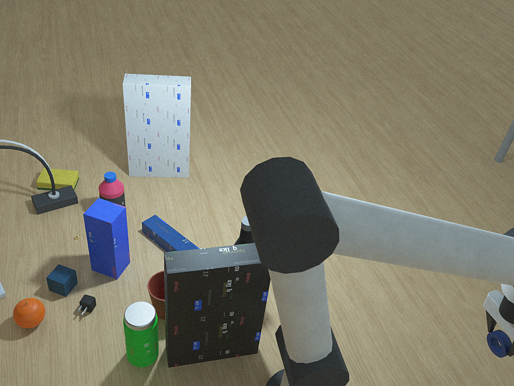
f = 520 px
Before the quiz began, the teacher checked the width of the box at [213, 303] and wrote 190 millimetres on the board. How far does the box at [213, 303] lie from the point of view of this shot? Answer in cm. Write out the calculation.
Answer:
Actual span ≈ 19.0 cm (given)
Opposite edges: (164, 310), (267, 299)
Span in the image = √((267 − 164)² + (310 − 299)²) = 104 px
Distance = focal length × actual span / span in the image = 520 × 19.0 / 104 = 95.0 cm
